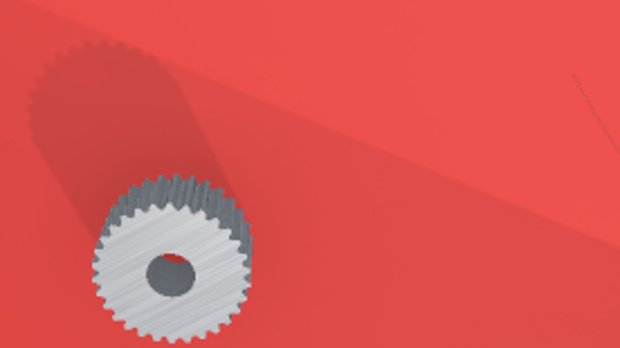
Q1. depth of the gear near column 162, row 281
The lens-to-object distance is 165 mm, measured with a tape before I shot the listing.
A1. 165 mm

